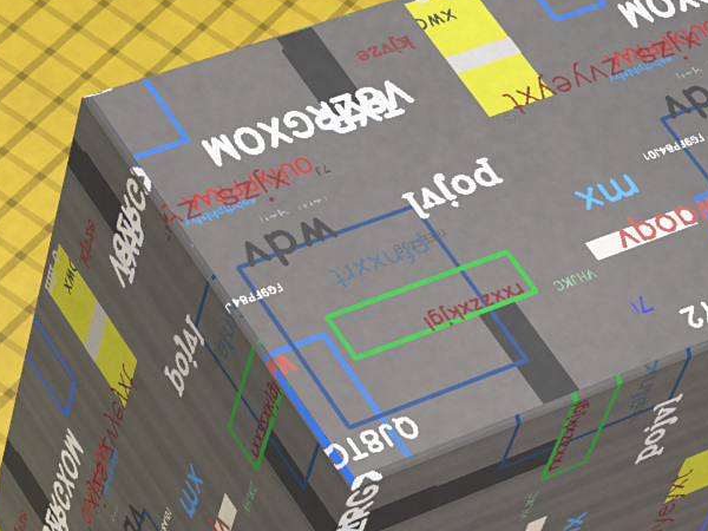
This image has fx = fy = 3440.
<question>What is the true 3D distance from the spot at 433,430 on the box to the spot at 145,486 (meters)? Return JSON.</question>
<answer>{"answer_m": 0.054}</answer>
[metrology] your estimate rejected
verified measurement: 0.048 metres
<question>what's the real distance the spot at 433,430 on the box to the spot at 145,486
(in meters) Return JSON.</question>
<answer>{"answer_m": 0.048}</answer>
